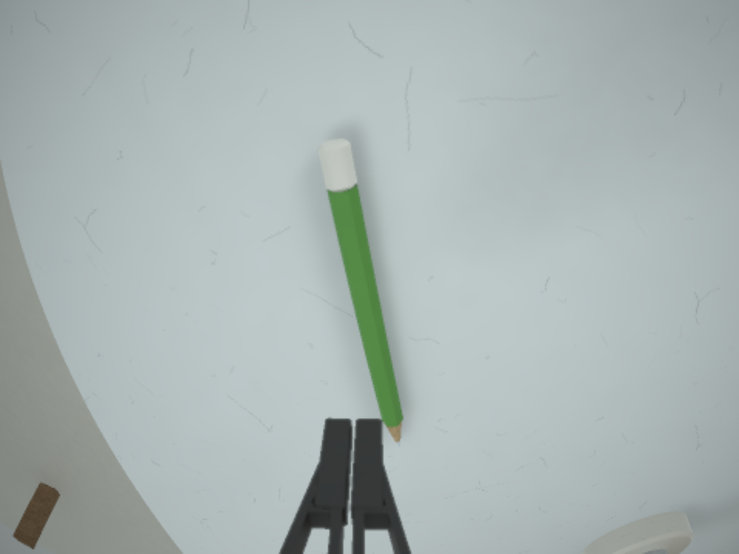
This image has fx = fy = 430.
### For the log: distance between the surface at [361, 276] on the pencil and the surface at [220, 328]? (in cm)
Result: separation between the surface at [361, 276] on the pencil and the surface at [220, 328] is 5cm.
5cm

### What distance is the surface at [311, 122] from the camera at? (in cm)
8.7cm

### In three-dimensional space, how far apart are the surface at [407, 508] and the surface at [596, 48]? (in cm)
18.4cm

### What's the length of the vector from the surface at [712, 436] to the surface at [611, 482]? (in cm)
5.1cm

